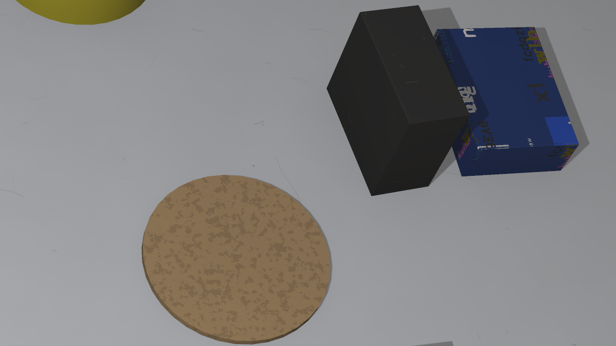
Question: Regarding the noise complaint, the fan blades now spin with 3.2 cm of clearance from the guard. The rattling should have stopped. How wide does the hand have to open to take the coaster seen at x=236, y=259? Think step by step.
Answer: Distance from the camera ~ 79.9 cm
Opposite edges: (150, 217), (320, 302)
Span in the image = sqrt((320 - 150)**2 + (302 - 217)**2) = 190 px
Focal length ~ 1470 px
Physical span = distance from the camera * span in the image / focal length = 79.9 * 190 / 1470 = 10.3 cm
